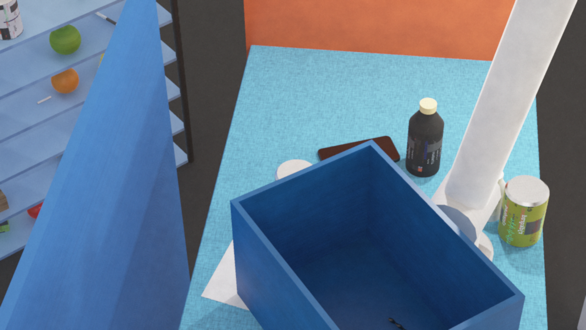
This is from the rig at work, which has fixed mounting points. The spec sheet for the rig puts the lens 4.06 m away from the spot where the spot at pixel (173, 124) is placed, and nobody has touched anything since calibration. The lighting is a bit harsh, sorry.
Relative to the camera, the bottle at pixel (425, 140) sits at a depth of 2.45 m.
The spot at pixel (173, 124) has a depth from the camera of 4.06 m.
